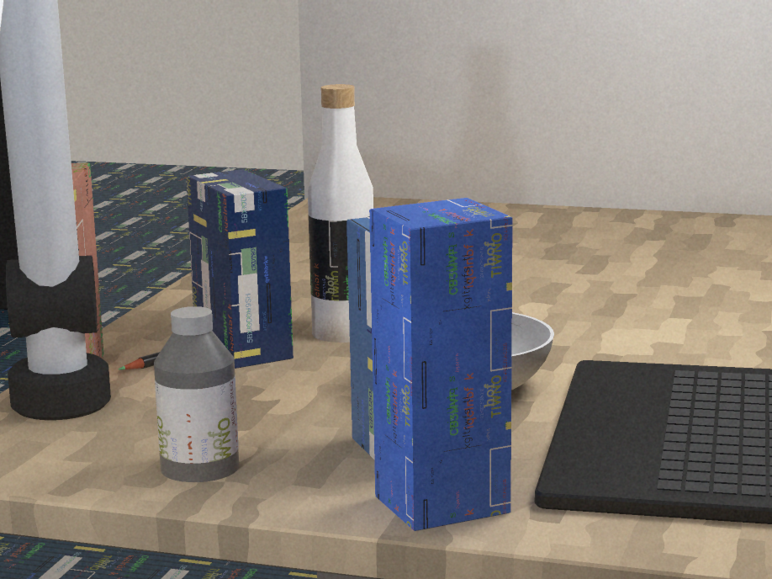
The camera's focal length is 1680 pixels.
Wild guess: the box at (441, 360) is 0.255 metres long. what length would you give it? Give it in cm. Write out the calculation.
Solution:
Depth ≈ 113.3 cm
Opposite edges: (440, 201), (447, 525)
Size in the image = √((447 - 440)² + (525 - 201)²) = 324 px
Actual size = depth × size in the image / focal length = 113.3 × 324 / 1680 = 21.9 cm
